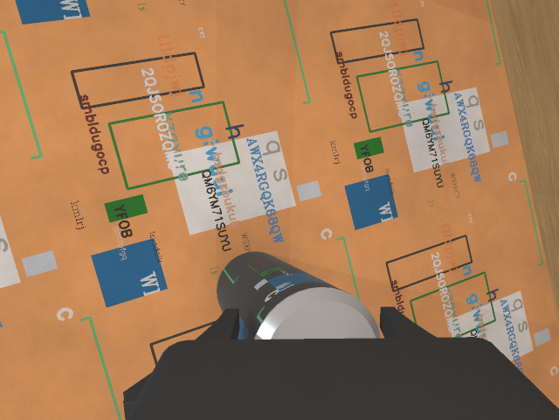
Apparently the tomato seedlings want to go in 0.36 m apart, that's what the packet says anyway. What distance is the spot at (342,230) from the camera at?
0.281 m
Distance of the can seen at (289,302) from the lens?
0.132 m
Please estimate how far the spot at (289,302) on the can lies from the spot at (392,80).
0.228 m
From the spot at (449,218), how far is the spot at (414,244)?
0.04 m
